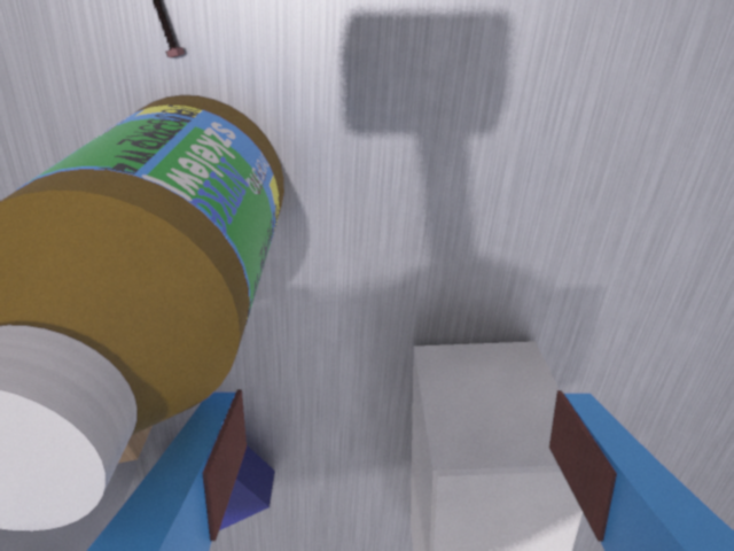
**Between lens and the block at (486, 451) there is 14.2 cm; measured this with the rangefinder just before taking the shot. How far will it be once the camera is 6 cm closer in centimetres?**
8.2 cm

